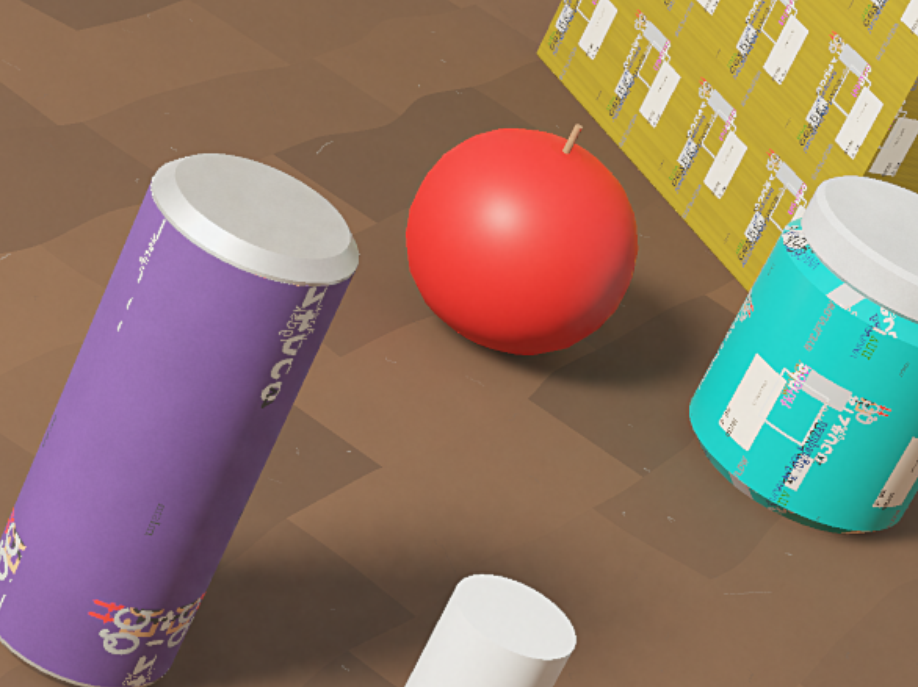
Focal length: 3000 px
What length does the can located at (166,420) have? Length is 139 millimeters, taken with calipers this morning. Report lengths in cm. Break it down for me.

Physical size ≈ 13.9 cm (given)
There's nothing to calculate: the length is 13.9 cm.
